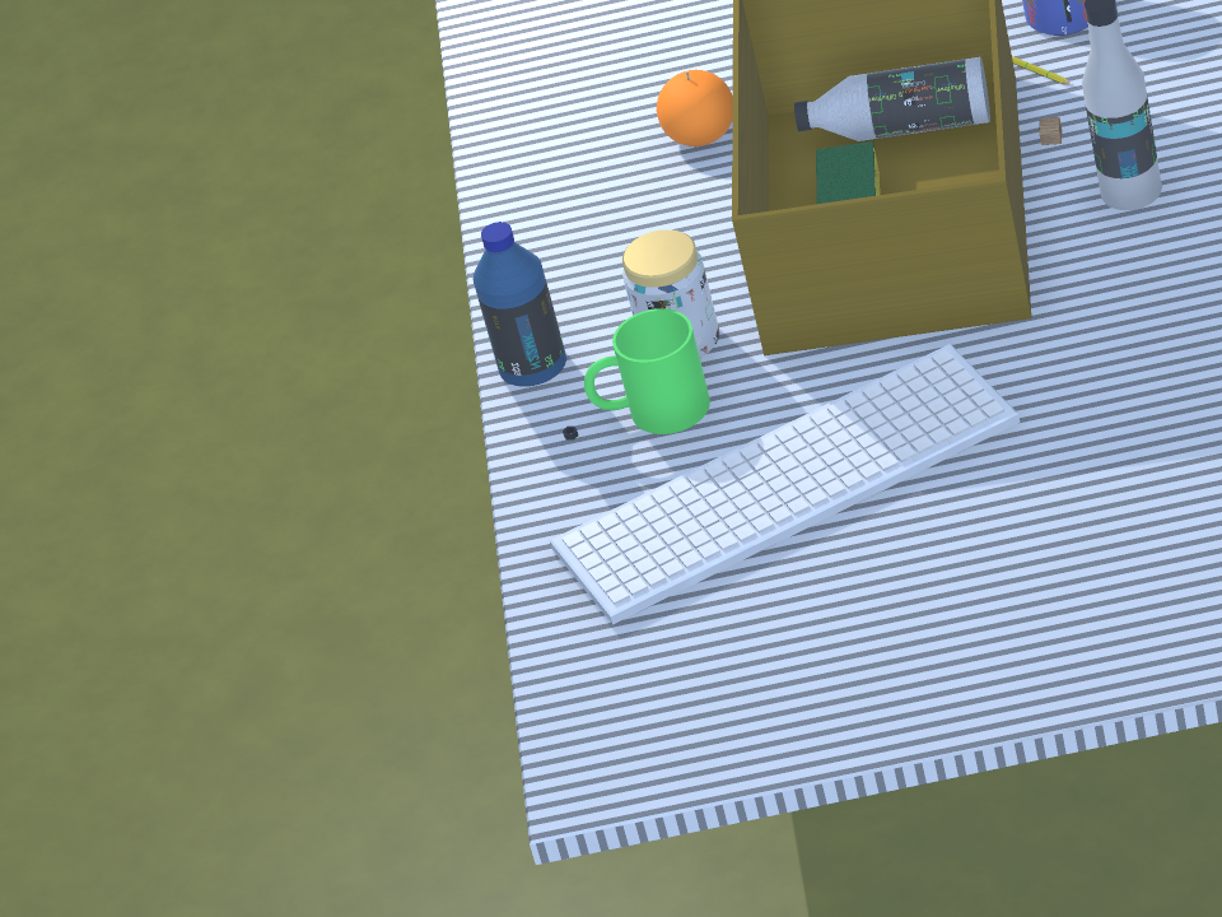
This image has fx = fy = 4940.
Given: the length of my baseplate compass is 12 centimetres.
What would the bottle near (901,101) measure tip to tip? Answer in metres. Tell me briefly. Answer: It comes to about 0.19 meters.
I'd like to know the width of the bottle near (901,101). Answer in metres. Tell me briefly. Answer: It's about 0.07 meters across.
